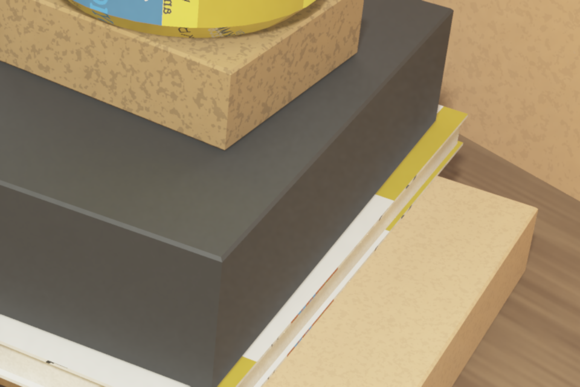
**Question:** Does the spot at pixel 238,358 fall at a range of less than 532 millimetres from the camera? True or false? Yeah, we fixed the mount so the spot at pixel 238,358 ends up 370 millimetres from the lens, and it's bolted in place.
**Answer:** true

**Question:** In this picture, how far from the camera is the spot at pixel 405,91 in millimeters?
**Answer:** 433 millimetres

